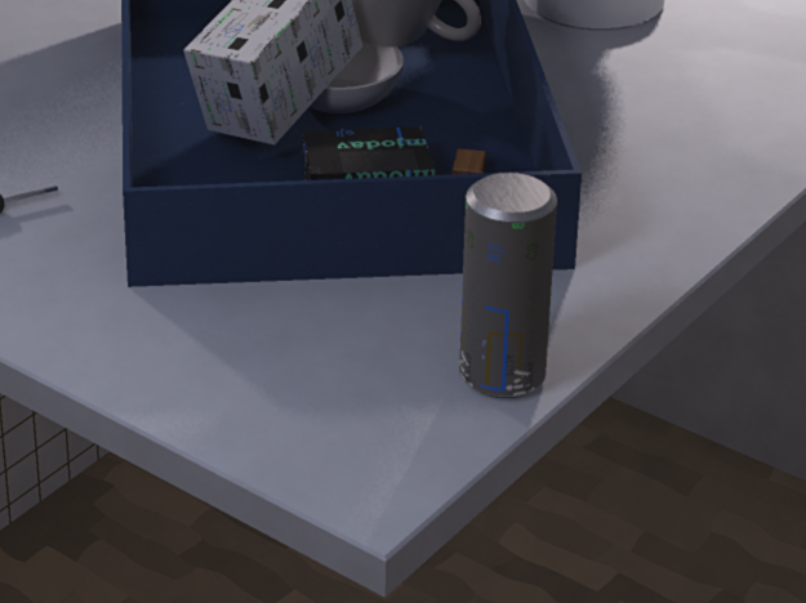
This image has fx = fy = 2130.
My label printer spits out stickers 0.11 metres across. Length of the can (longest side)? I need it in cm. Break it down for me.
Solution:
Distance ≈ 128.0 cm
Endpoints: (502, 397), (512, 173)
Size in pixels = √((512 − 502)² + (397 − 173)²) = 224 px
Physical size = distance × size in pixels / focal length = 128.0 × 224 / 2130 = 13.5 cm
